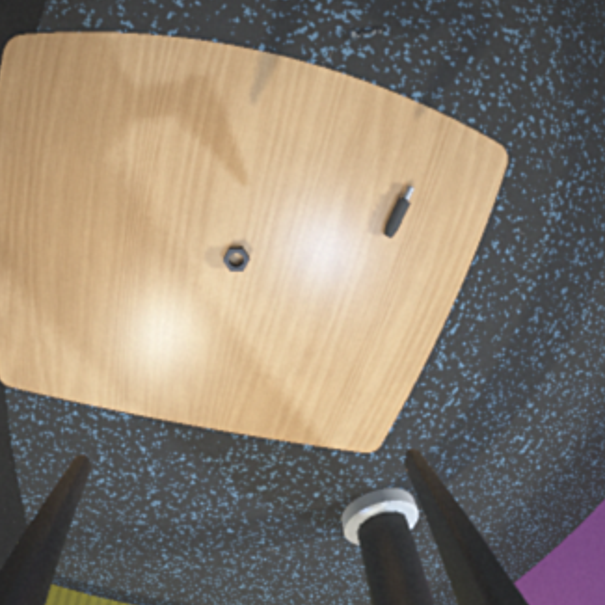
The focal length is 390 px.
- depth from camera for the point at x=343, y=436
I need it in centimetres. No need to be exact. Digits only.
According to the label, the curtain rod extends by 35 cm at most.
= 35
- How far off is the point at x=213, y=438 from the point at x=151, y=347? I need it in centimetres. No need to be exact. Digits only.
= 11
